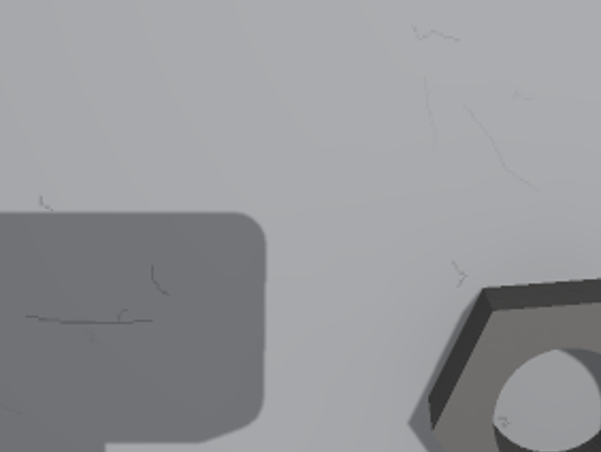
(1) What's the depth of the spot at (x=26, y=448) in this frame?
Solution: 0.202 metres.
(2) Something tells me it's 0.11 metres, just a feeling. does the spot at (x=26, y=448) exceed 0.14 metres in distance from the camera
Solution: Yep.
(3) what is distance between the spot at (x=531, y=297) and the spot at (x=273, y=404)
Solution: 0.051 metres.
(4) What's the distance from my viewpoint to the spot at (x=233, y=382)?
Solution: 0.197 metres.
